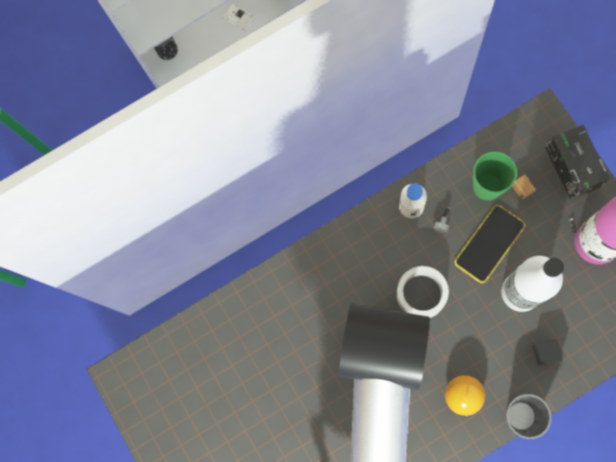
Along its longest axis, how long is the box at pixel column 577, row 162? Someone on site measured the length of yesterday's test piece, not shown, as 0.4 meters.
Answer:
around 0.12 meters
